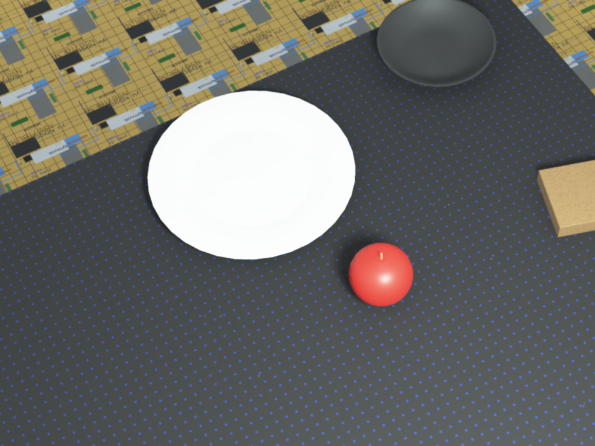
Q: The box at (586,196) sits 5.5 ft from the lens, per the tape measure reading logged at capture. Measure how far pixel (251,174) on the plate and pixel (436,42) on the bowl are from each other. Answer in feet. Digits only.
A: 1
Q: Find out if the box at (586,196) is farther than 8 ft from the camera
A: No.
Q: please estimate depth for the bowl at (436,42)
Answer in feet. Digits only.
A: 6
